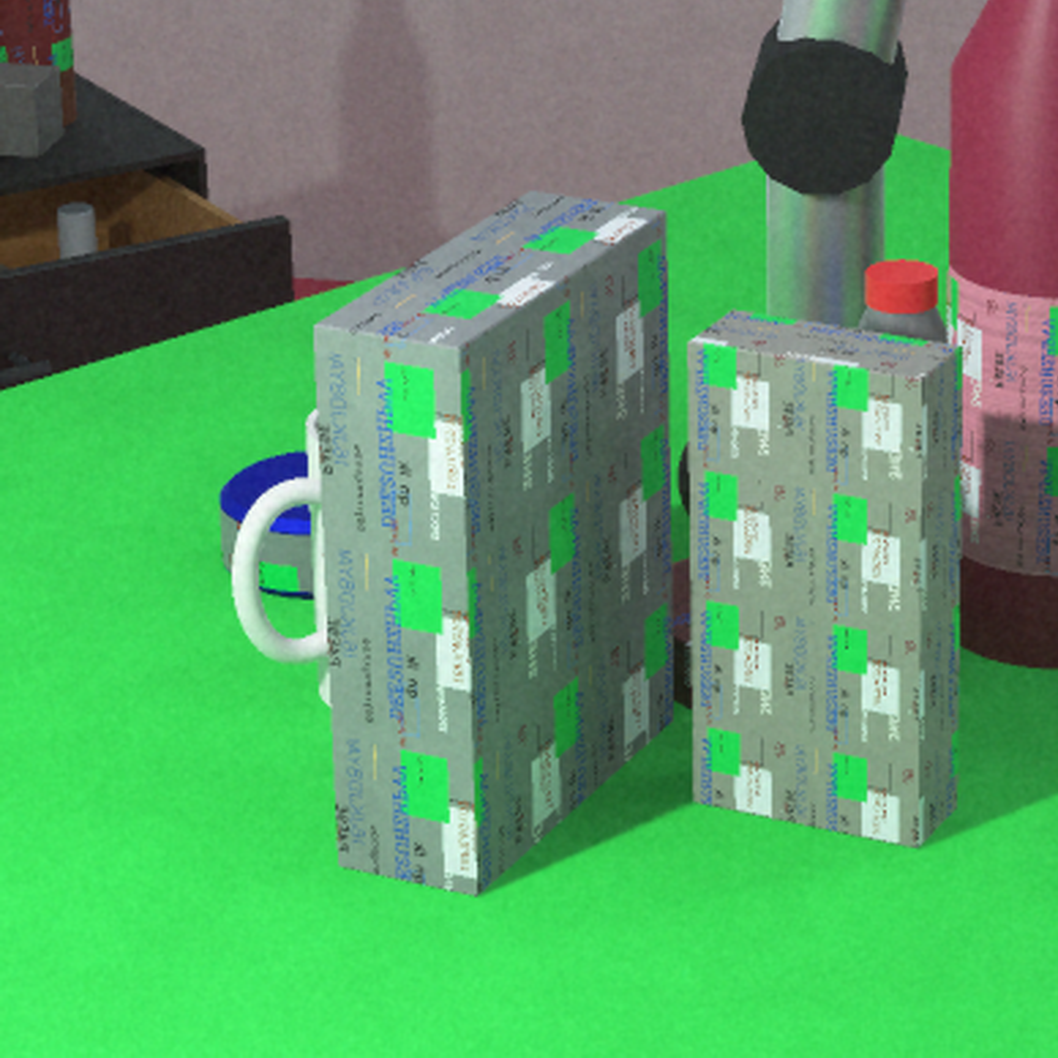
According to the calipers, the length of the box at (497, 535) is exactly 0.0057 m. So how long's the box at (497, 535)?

0.0057 m can't be right. It looks like about 0.24 m.

